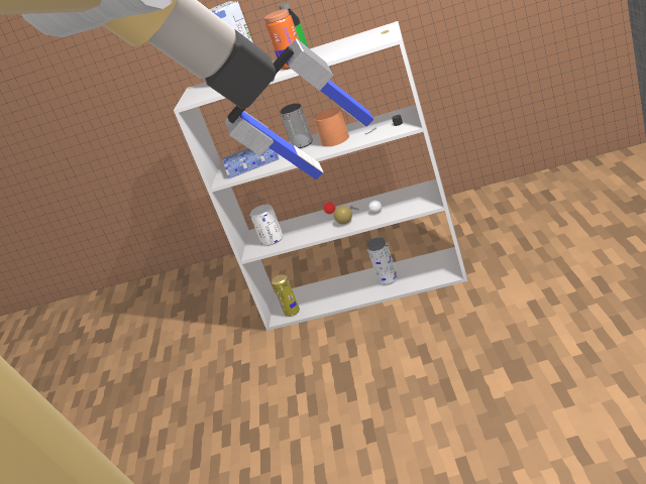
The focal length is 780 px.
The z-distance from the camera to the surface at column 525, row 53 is 2680 mm.
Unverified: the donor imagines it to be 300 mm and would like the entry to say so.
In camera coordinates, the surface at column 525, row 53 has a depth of 2680 mm.
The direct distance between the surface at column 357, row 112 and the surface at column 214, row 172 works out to 1564 mm.
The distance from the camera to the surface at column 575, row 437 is 1740 mm.
